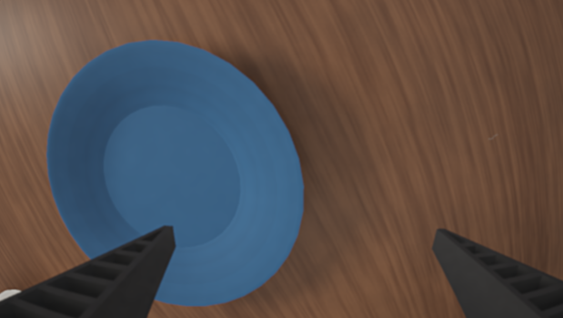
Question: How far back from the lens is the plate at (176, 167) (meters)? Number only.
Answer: 0.176

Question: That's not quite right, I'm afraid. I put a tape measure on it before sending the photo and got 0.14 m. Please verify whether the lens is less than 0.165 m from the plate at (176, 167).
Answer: yes

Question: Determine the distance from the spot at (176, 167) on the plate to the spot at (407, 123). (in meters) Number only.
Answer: 0.107

